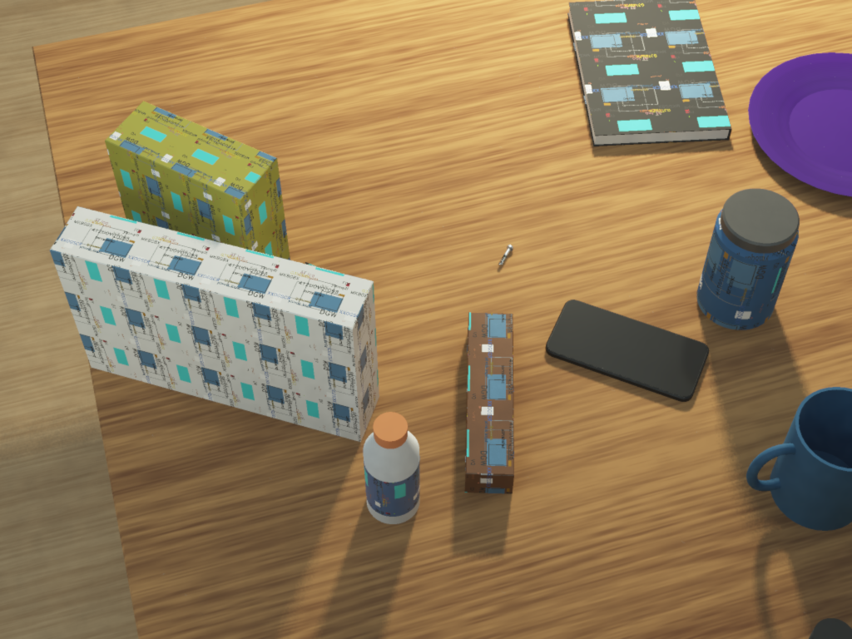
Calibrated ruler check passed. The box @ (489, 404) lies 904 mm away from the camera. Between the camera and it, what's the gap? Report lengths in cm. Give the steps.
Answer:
Distance from the camera ≈ 90.4 cm (from the question)
Answer: 90.4 cm
